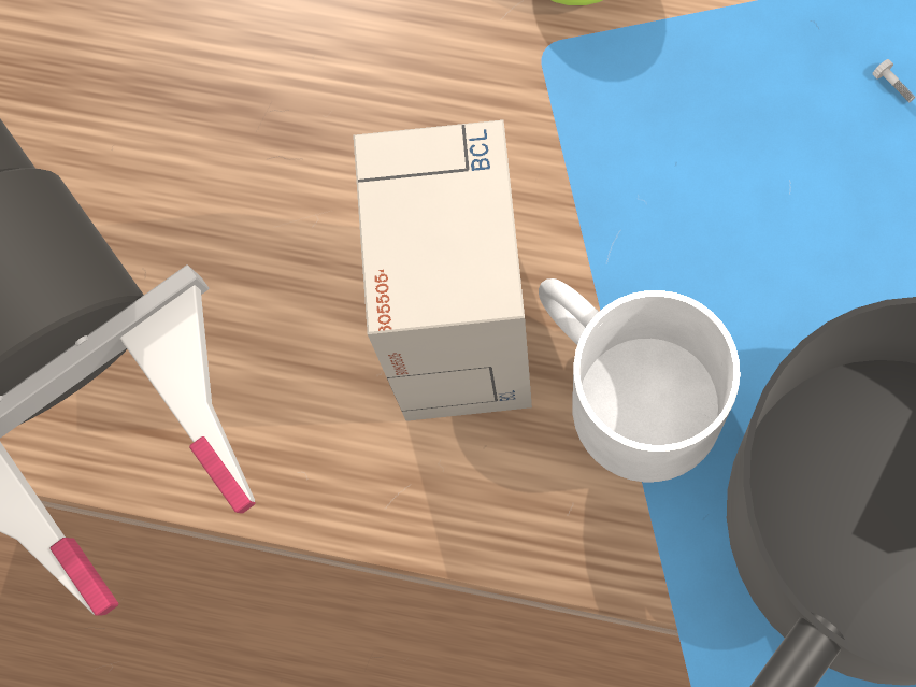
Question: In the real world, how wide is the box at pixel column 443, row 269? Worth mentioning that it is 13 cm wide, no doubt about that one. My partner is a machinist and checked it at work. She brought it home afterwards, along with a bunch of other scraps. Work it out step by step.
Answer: Actual size = 13.0 cm (from the question)
No estimate is needed, so the answer is 13.0 cm.
